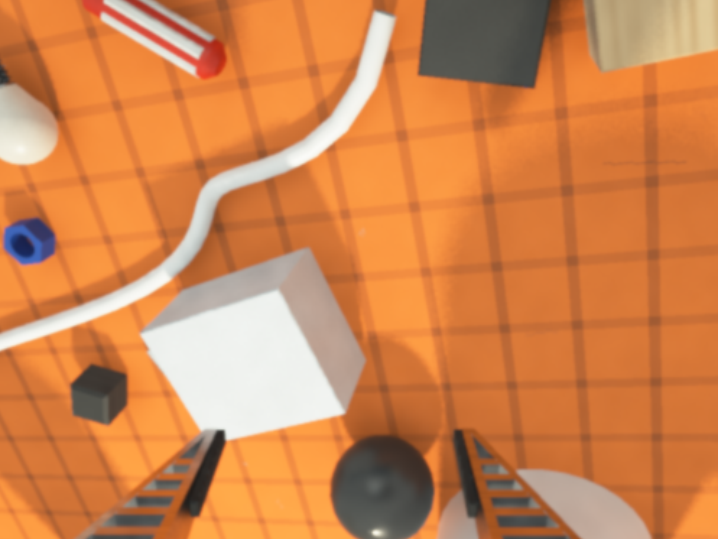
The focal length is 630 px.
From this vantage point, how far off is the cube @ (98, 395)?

10.2 in.

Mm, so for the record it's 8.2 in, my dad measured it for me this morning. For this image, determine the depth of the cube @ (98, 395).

8.2 in.

